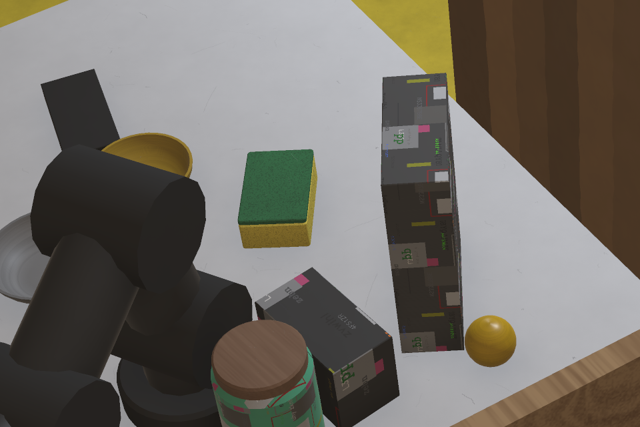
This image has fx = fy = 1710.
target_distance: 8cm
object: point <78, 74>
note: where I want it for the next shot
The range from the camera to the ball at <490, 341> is 155cm.
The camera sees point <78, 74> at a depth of 195cm.
